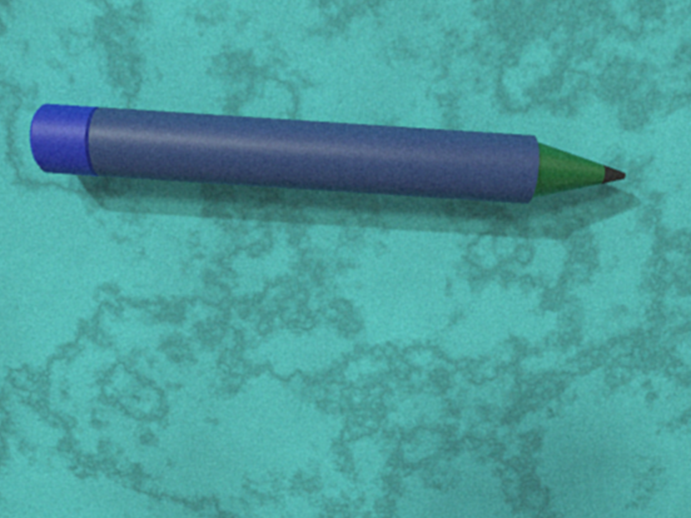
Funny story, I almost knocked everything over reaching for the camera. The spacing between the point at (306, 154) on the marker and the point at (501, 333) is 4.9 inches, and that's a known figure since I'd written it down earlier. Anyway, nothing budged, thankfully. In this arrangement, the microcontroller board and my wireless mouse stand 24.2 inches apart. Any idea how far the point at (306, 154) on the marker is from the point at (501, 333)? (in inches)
4.9 inches
